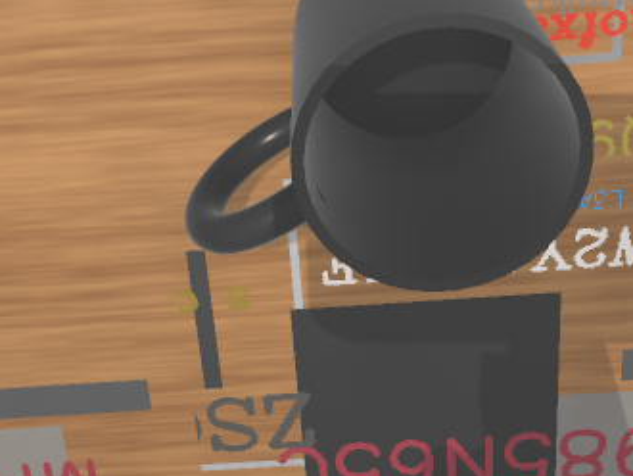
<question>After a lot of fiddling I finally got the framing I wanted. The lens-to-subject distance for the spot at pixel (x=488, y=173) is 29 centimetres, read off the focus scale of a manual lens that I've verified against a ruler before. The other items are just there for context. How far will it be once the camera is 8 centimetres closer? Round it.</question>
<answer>21 centimetres</answer>
